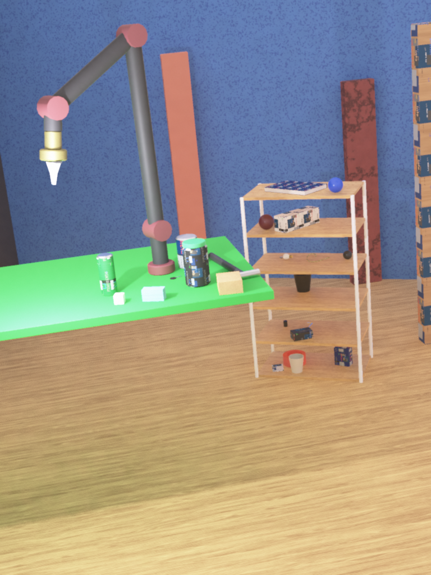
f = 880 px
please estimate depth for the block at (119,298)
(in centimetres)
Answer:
Estimated at 277cm.
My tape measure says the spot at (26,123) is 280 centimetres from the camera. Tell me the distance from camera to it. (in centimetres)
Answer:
280cm, as you mentioned.
